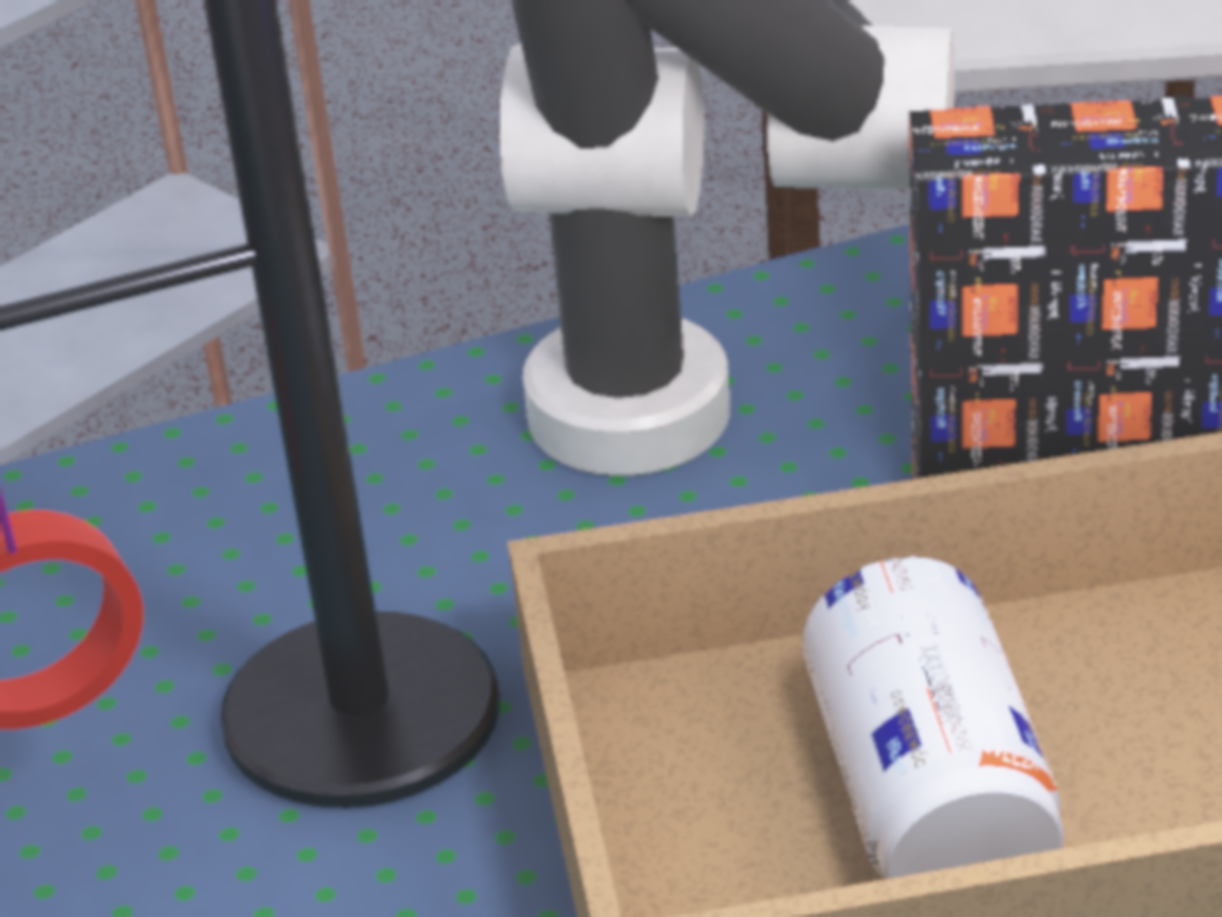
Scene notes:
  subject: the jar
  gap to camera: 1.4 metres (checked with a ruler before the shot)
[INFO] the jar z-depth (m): 1.4
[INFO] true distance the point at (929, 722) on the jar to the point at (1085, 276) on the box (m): 0.27
